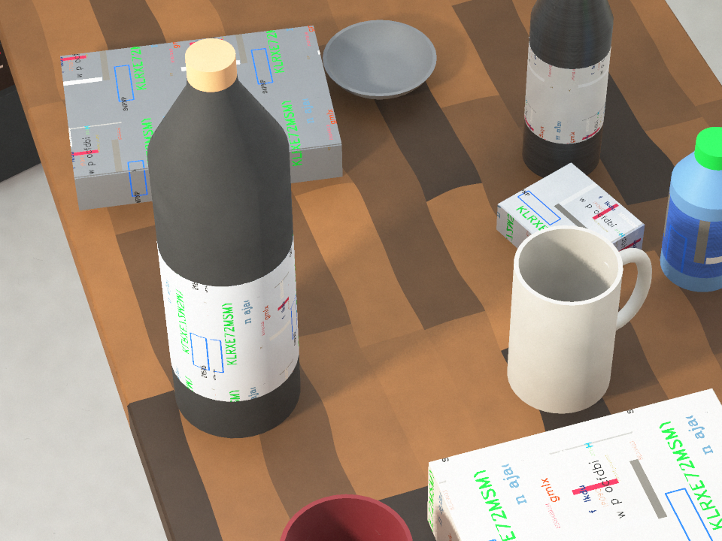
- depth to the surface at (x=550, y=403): 148 centimeters
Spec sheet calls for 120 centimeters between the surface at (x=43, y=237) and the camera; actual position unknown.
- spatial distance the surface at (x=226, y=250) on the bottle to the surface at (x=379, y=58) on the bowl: 44 centimeters
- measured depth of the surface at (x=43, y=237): 271 centimeters
